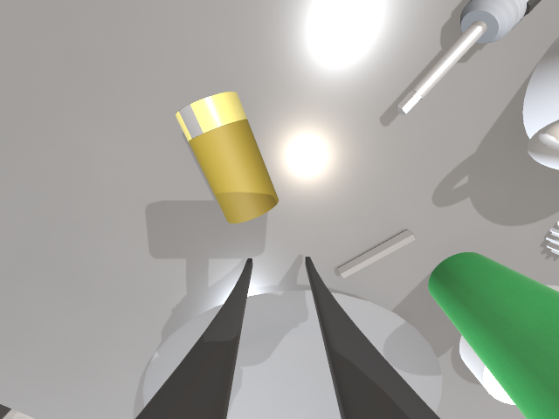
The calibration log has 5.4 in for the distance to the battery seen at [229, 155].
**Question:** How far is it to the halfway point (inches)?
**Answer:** 2.7

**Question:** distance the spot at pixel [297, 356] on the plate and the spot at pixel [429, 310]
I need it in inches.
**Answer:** 6

